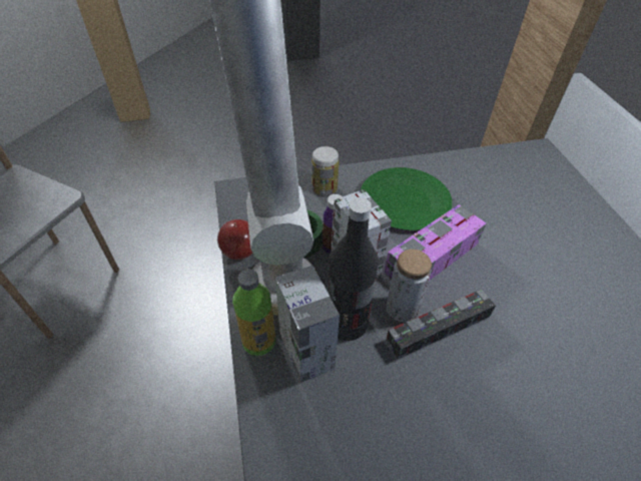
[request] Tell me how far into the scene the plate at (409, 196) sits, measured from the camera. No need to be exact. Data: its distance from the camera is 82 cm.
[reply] 82 cm
